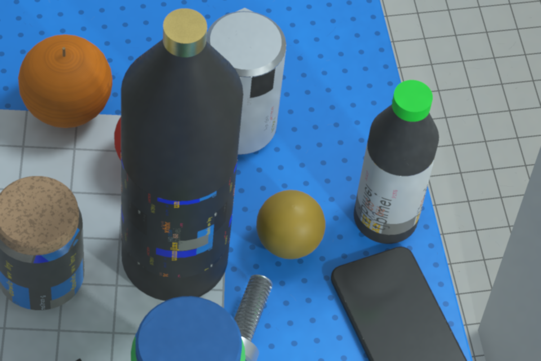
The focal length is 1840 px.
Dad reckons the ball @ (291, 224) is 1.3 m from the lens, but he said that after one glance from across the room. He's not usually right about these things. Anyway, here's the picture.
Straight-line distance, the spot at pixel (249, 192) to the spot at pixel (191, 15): 0.32 m.
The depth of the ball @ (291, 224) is 1.48 m.
